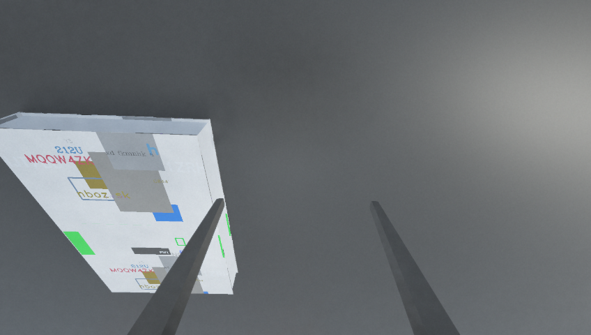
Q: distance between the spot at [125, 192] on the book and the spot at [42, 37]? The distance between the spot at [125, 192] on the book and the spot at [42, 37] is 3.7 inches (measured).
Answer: 3.7 inches
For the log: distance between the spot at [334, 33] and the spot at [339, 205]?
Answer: 5 inches
